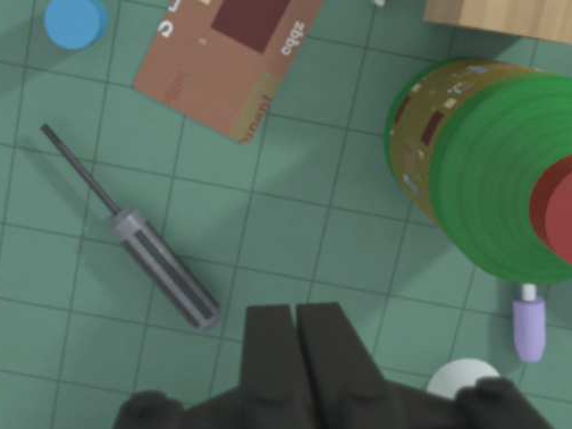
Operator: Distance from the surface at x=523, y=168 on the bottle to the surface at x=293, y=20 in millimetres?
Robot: 136
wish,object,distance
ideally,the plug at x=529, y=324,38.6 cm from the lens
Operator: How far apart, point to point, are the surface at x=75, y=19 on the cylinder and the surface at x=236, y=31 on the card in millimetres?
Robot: 66
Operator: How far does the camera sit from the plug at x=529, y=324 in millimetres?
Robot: 380
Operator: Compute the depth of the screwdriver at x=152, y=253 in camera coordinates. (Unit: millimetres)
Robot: 359
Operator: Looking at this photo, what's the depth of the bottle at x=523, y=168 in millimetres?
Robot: 254
